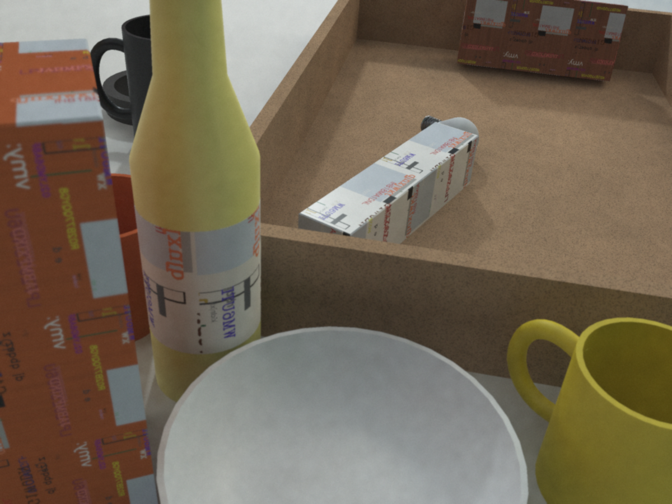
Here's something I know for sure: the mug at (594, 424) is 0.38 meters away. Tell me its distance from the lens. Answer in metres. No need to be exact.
0.38 meters.

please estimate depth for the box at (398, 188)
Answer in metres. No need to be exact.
Approximately 0.63 meters.

